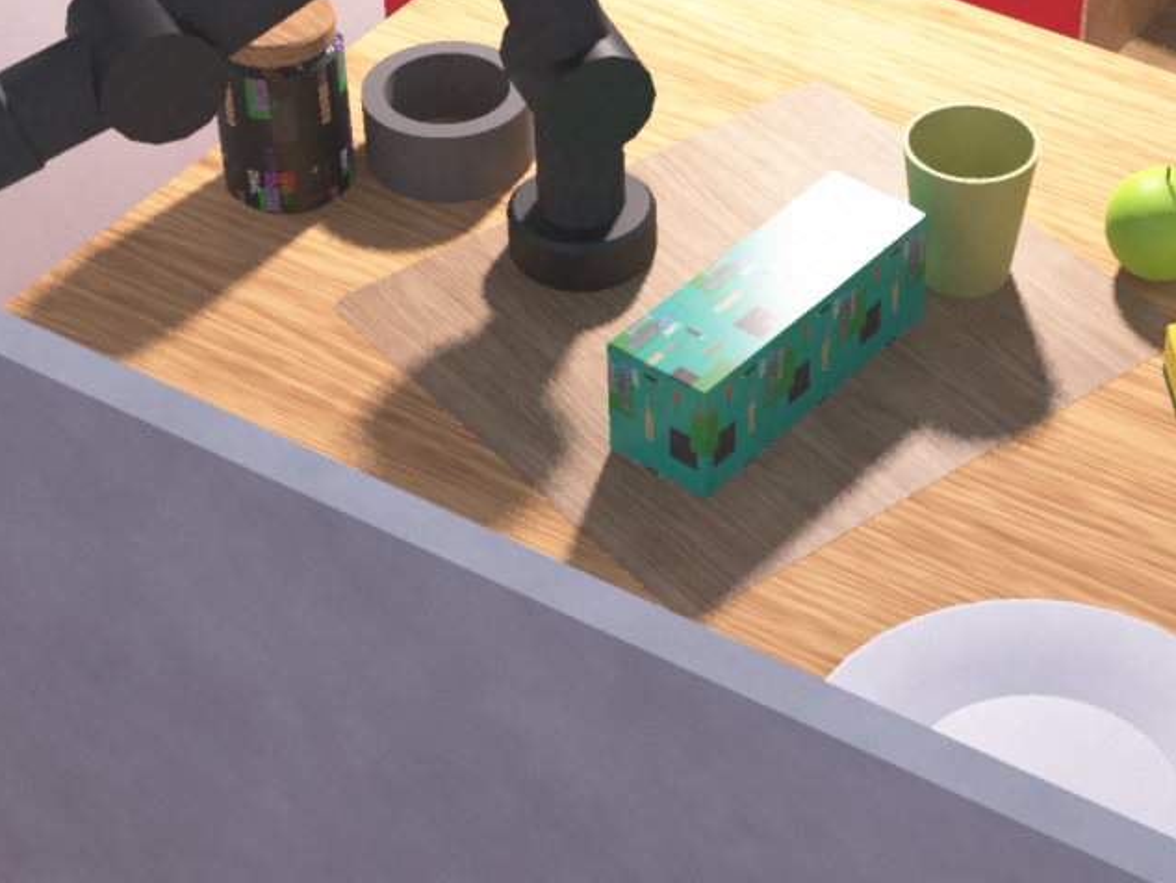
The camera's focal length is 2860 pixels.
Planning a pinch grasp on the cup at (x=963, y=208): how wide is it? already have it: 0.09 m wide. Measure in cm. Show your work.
Real size ≈ 9.0 cm (given)
No estimate is needed, so the answer is 9.0 cm.
